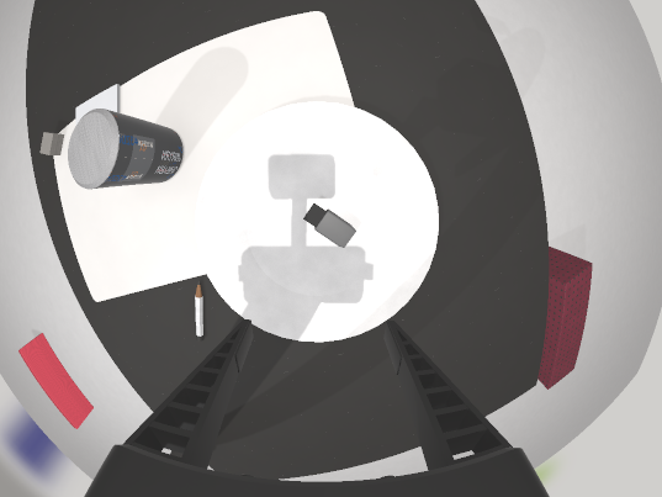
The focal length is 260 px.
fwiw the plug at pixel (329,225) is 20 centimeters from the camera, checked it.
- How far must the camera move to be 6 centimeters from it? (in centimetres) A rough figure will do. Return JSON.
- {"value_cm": 14}
